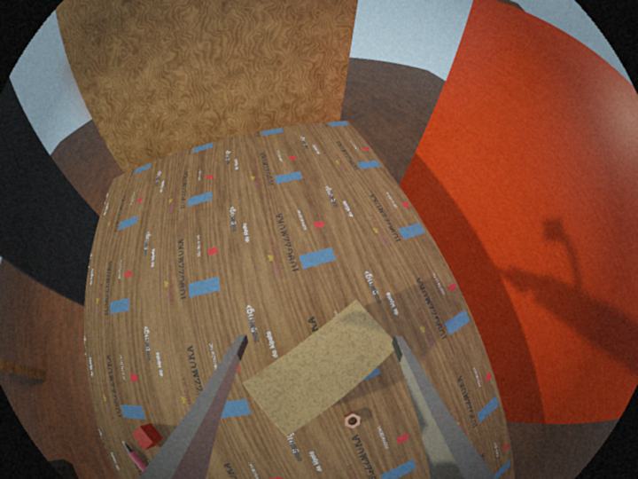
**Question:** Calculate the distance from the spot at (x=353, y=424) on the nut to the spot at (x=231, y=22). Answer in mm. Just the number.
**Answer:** 635

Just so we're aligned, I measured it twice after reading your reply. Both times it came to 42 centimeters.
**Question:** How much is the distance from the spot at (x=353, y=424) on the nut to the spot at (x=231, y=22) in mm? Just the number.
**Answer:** 420

